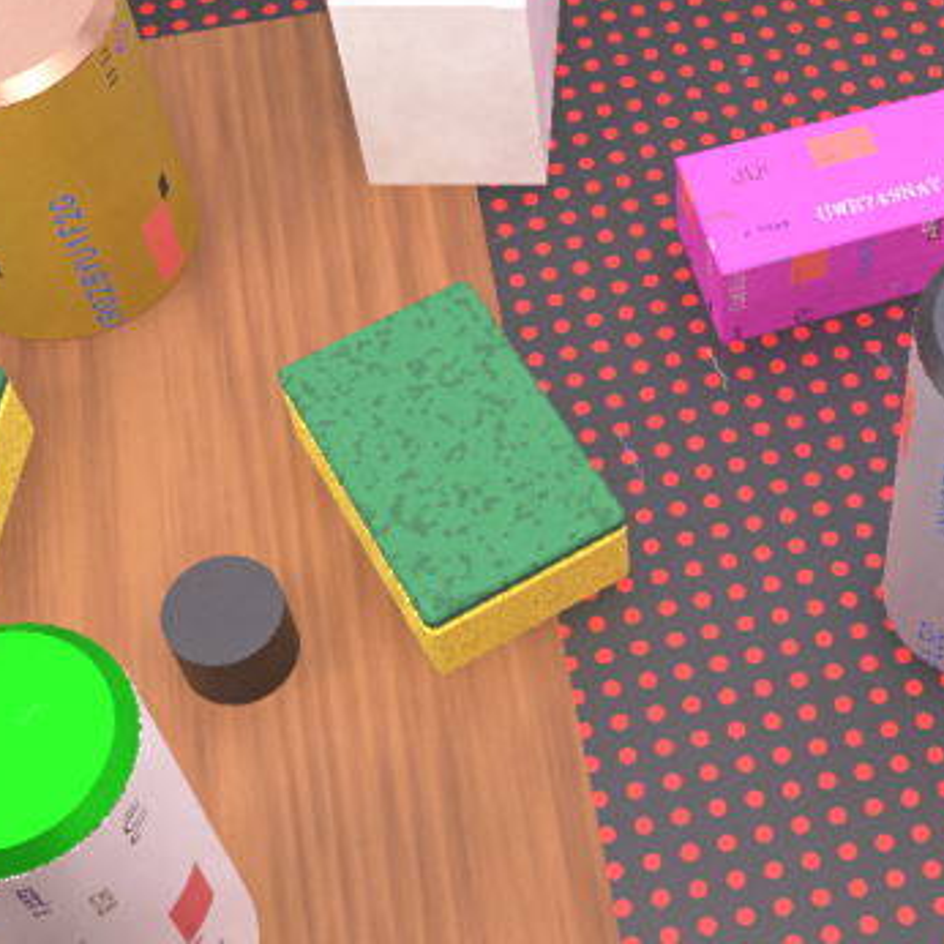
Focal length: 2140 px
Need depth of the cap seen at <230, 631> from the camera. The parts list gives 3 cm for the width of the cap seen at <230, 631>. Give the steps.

Physical span = 3.0 cm (your figure)
Opposite edges: (175, 658), (285, 603)
Span in pixels = √((285 - 175)² + (658 - 603)²) = 123 px
Depth = focal length × physical span / span in pixels = 2140 × 3.0 / 123 = 52.2 cm
